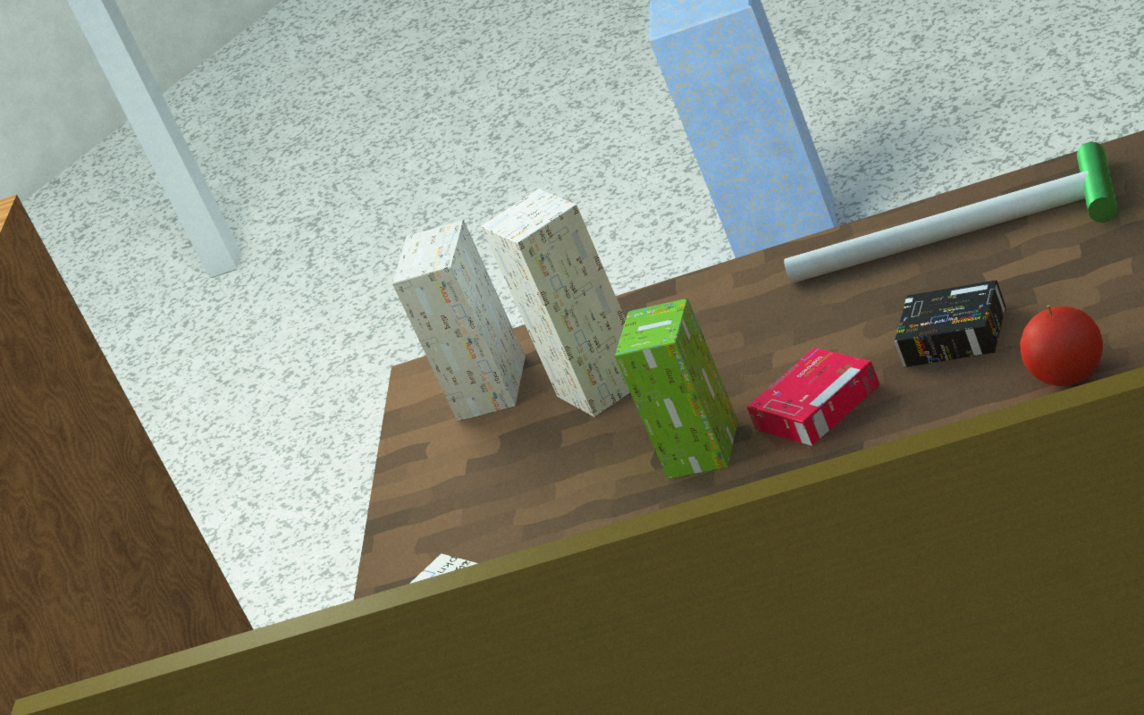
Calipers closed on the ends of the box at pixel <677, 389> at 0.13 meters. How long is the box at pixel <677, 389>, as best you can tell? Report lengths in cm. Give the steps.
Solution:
Physical size = 13.0 cm (your figure)
So the length is 13.0 cm.
